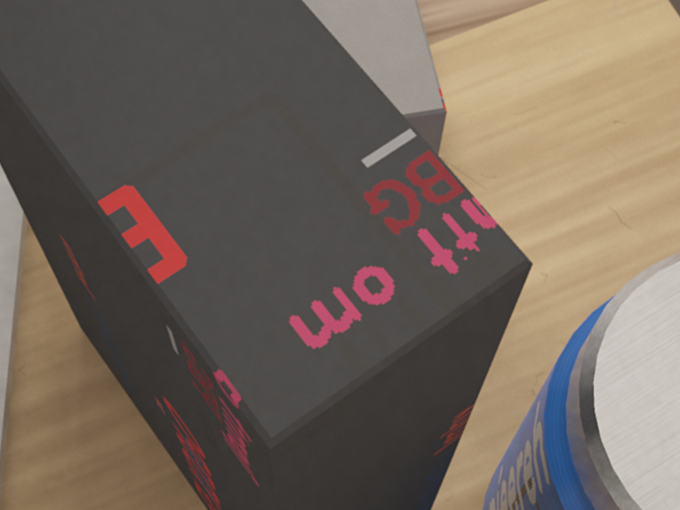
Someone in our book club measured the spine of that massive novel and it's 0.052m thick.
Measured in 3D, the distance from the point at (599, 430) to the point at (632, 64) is 0.188m.
